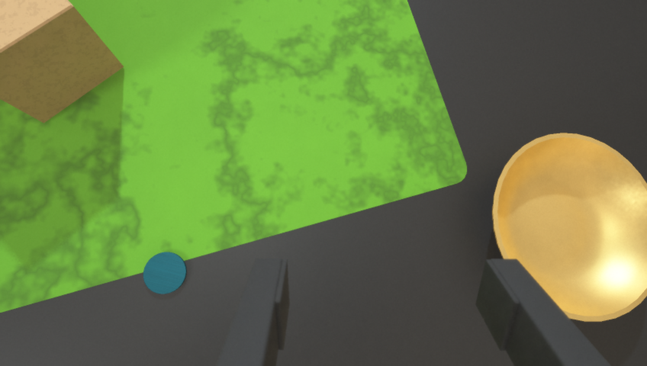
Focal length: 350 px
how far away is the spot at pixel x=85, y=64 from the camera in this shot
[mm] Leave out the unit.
200
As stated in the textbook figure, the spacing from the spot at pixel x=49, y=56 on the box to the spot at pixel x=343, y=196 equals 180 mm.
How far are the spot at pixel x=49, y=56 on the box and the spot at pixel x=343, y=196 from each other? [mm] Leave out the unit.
180
